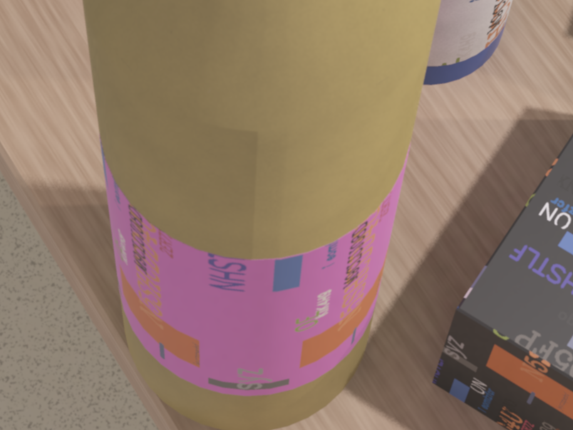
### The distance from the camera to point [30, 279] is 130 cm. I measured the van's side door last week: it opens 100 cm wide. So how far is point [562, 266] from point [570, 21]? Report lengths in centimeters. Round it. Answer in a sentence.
I get 14 cm.

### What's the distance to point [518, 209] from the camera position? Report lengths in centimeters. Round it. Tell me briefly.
61 cm from the camera.

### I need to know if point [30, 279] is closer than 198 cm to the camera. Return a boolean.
True

